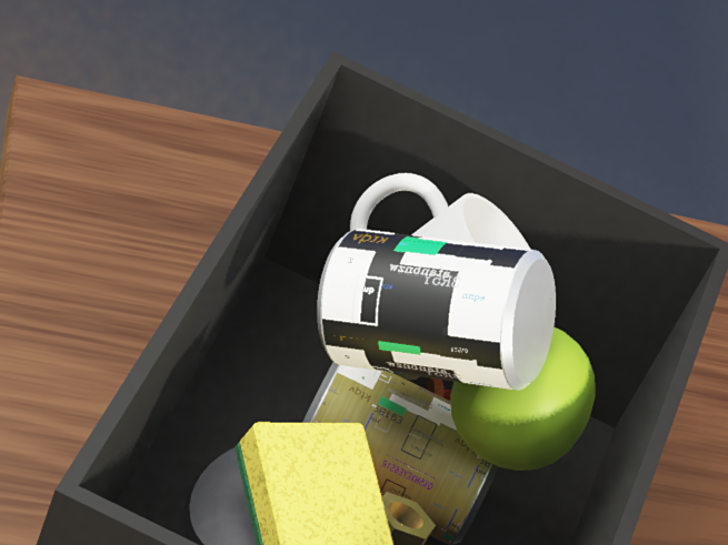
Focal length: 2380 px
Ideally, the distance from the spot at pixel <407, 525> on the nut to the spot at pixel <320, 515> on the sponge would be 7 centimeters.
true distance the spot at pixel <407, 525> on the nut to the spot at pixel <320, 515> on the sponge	8 centimeters
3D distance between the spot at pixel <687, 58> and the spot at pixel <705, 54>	3 centimeters
